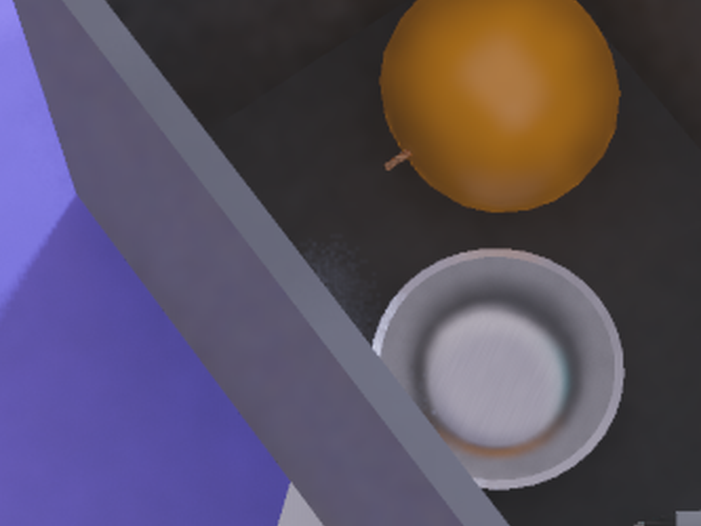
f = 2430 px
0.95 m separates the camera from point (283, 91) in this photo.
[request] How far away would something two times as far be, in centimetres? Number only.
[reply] 190
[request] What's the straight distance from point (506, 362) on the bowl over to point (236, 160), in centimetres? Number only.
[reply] 13.2
